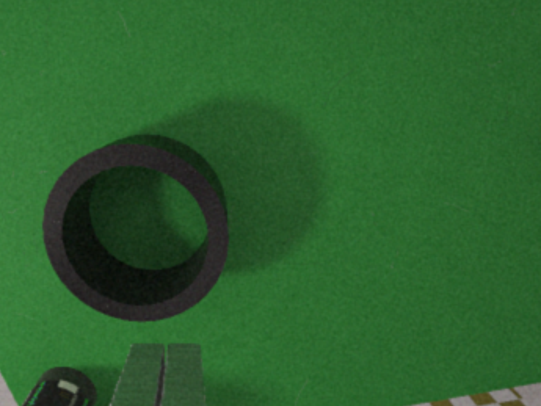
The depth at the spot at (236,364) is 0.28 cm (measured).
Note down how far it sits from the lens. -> About 0.28 metres, going by the photo. Is 0.28 cm a typo?
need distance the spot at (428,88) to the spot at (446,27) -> ~0.029 metres
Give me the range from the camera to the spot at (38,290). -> ~0.249 metres
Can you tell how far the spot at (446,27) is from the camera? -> ~0.243 metres
